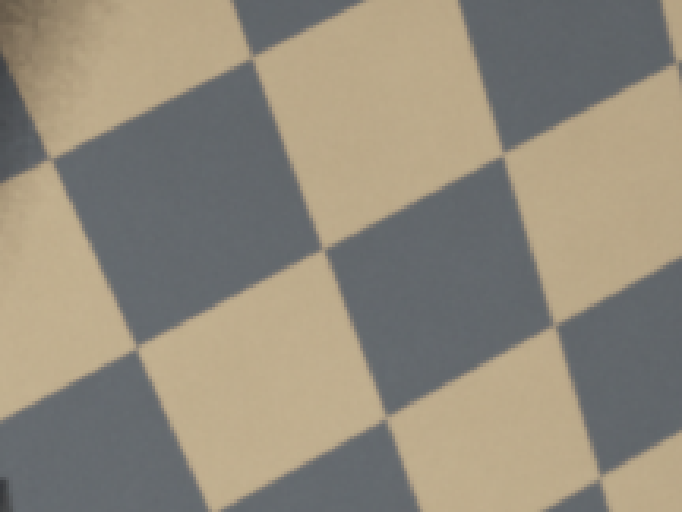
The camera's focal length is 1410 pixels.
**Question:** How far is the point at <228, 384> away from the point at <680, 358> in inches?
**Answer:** Approx. 4.5 in.

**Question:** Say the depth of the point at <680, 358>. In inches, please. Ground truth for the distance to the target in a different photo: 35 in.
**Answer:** Approx. 13.7 in.

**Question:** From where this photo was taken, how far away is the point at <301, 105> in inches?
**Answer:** Approx. 11.2 in.

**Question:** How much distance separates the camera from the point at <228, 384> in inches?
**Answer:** Approx. 11.7 in.

